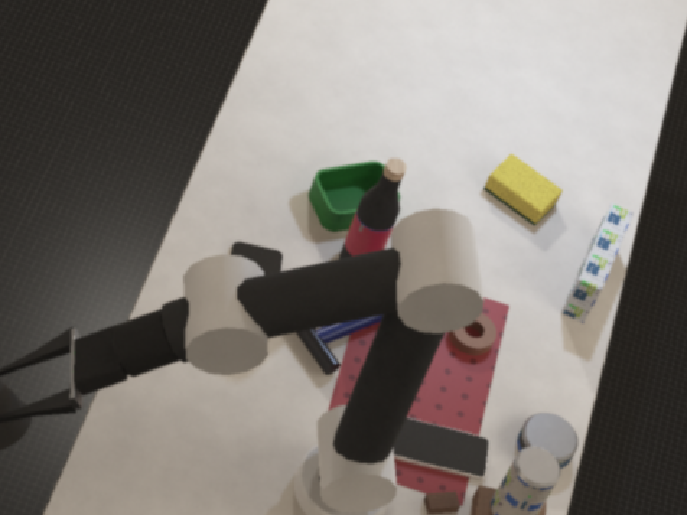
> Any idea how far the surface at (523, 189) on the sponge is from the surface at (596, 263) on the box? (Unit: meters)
Roughly 0.2 m in a straight line.
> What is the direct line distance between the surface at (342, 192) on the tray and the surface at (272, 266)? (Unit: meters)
About 0.2 m apart.
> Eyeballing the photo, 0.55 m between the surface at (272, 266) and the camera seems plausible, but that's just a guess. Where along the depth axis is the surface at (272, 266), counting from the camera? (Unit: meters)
Estimated at 3.18 m.
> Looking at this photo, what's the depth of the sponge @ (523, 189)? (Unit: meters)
Roughly 3.36 m from the viewpoint.
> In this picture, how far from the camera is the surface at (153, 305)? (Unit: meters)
The surface at (153, 305) sits about 3.1 m away.
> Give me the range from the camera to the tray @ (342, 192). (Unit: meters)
The tray @ (342, 192) sits about 3.31 m away.
